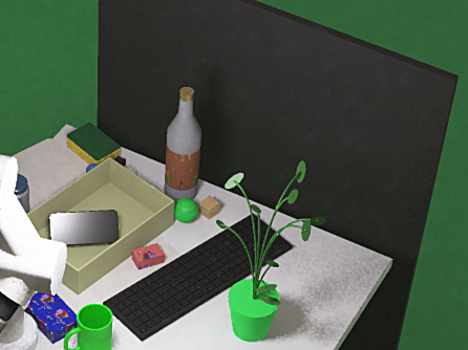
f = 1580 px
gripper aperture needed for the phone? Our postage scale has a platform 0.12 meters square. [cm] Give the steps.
Depth ≈ 345.4 cm
Edge pixels: (83, 212), (84, 243)
Span in pixels = √((84 − 83)² + (243 − 212)²) = 31 px
Real span = depth × span in pixels ÷ focal length = 345.4 × 31 ÷ 1580 = 6.8 cm
